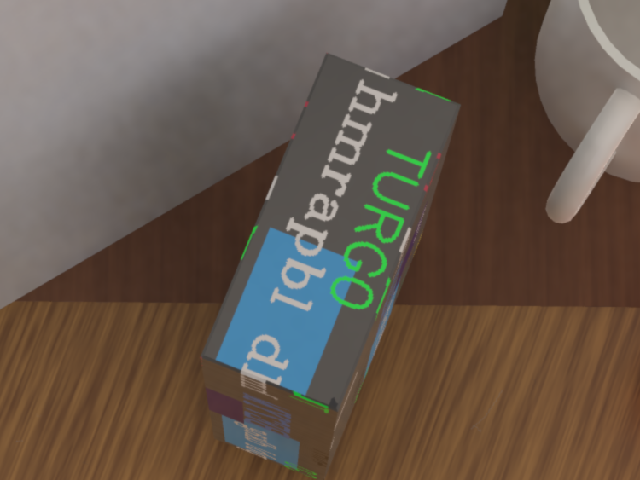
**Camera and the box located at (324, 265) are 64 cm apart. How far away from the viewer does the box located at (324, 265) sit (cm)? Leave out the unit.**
64

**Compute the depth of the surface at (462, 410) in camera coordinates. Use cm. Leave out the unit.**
80.6

